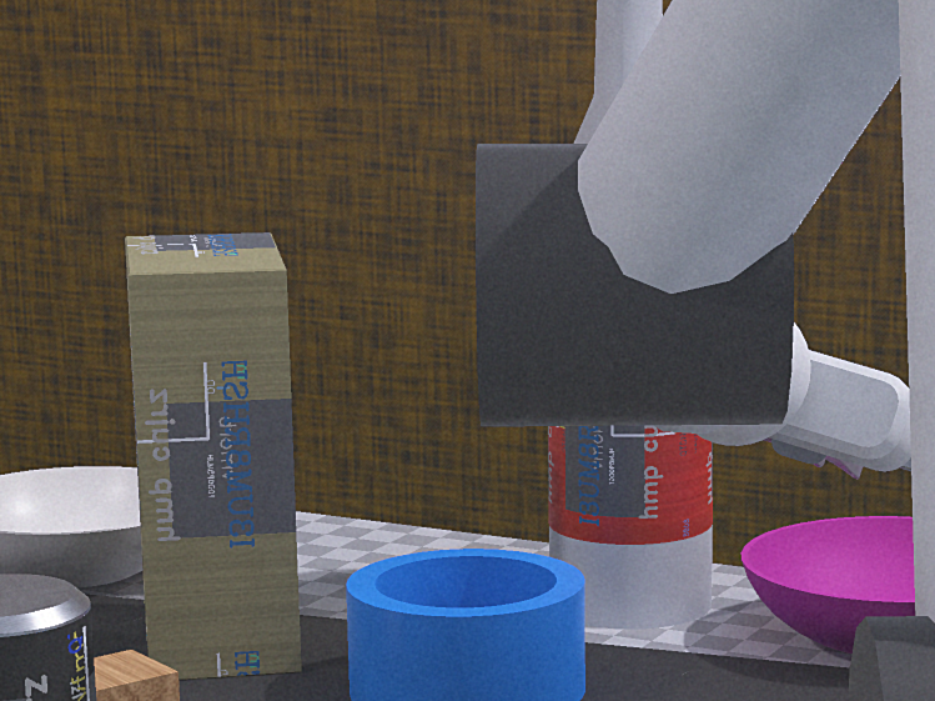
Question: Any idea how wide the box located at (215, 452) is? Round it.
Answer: 6cm

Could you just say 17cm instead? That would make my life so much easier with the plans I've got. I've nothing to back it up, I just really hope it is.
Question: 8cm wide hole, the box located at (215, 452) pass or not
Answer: Yes

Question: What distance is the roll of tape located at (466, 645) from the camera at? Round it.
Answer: 107cm

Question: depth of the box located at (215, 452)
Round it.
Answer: 112cm

